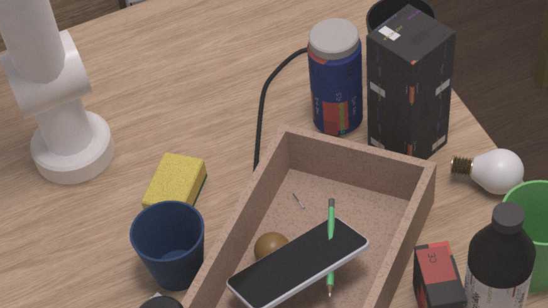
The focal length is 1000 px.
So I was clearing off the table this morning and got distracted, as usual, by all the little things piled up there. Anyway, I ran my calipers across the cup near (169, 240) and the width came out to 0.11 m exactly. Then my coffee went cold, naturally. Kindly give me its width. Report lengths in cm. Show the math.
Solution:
True size = 11.0 cm, as given
So the width is 11.0 cm.
